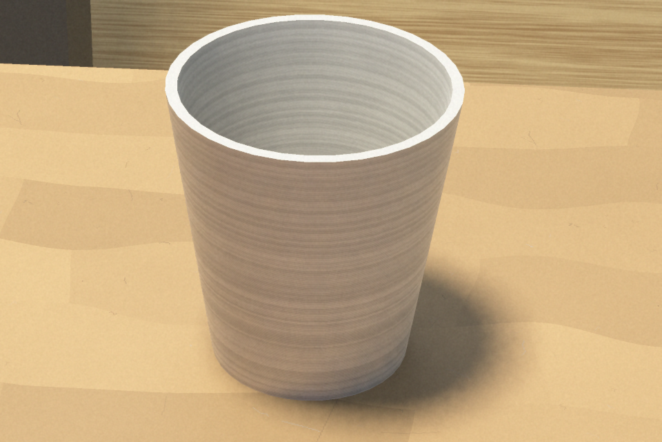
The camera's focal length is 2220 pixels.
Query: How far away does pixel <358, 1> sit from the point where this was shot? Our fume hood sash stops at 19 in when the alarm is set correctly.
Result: I'd estimate 102.2 in.
